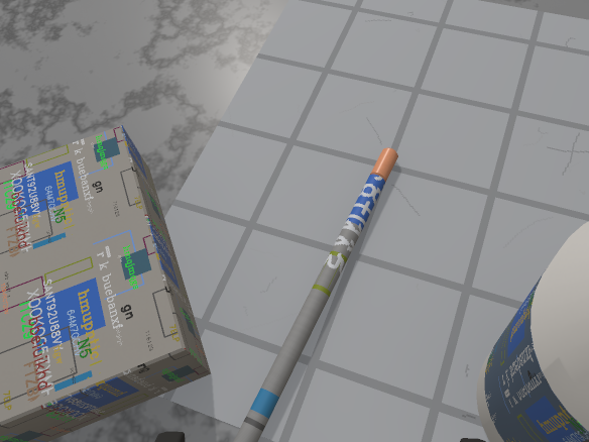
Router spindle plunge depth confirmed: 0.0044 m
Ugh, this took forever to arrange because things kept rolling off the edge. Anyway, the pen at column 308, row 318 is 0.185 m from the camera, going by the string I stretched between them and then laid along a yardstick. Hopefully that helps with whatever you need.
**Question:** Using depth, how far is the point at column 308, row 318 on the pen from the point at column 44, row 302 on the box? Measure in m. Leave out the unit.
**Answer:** 0.083

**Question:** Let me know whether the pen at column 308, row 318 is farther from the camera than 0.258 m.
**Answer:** no

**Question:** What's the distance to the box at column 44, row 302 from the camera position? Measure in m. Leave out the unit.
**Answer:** 0.174

